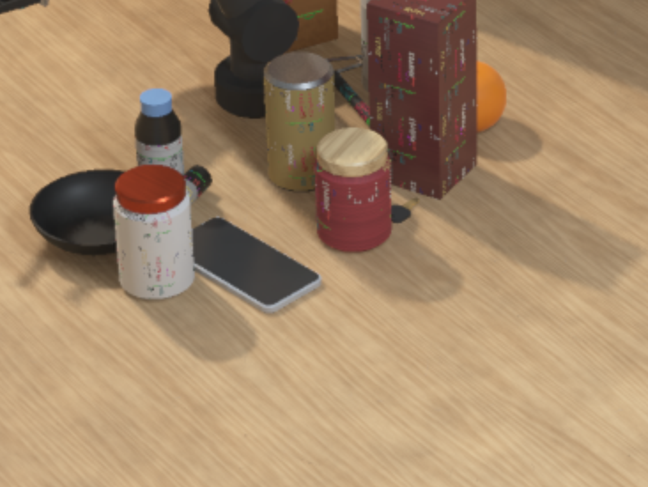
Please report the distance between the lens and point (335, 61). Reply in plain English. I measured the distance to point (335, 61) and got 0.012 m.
It looks closer to 3.16 m, so I'd double-check that 0.012 m.

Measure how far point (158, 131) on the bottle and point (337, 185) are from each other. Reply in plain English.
About 0.2 m.

